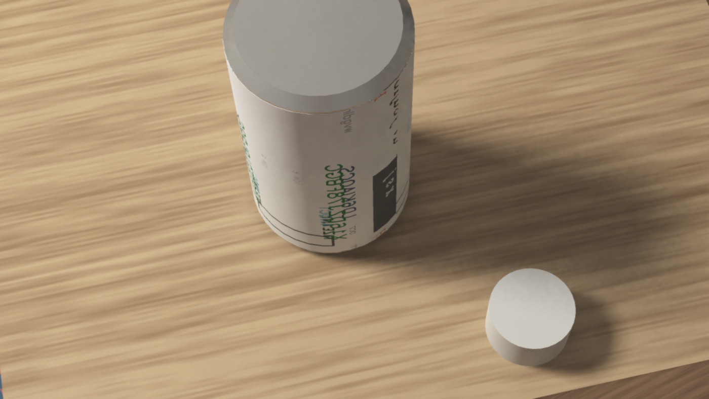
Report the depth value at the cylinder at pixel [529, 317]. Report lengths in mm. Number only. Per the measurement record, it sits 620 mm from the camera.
620
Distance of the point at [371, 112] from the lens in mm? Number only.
544
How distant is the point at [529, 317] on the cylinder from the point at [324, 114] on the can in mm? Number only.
161
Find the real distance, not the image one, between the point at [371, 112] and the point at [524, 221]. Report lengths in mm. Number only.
159
